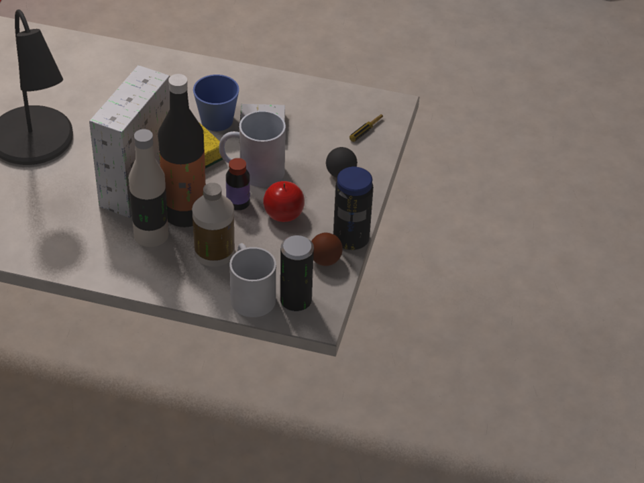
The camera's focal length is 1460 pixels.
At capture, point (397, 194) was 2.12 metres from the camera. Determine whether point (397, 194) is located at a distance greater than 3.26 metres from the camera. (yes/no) no
